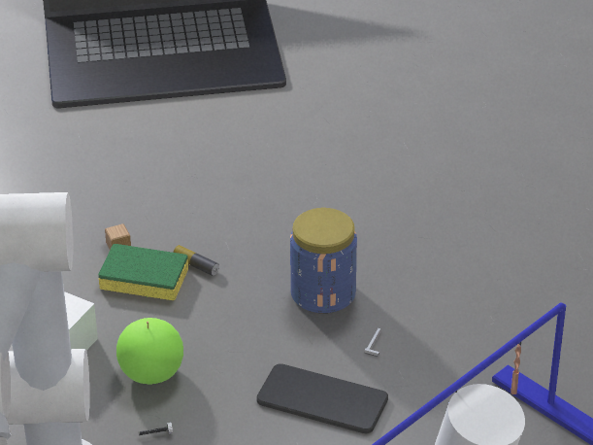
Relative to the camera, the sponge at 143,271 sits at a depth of 2.39 m.
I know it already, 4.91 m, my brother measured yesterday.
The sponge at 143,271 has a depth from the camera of 4.91 m.
